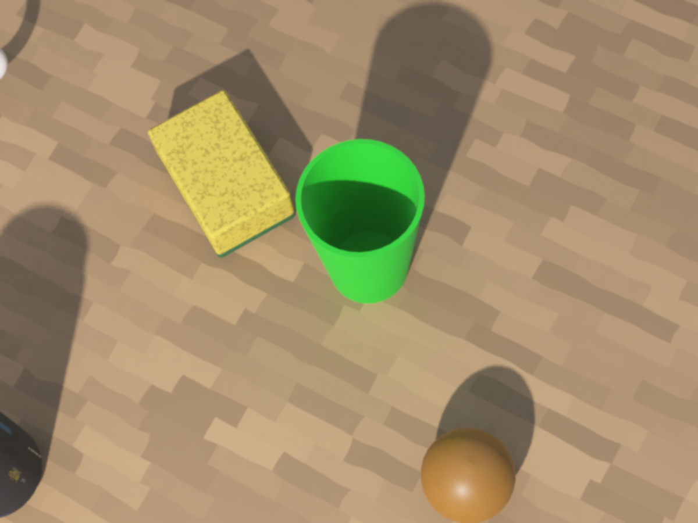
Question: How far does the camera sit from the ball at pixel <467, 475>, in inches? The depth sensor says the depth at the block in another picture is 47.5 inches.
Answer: 29.7 inches from the camera.

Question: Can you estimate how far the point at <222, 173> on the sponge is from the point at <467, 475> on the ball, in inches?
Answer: Estimated: 10 inches.

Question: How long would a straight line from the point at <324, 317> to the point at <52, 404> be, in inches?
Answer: ~7.2 inches

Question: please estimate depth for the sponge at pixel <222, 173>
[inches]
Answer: About 33.5 inches from the camera.

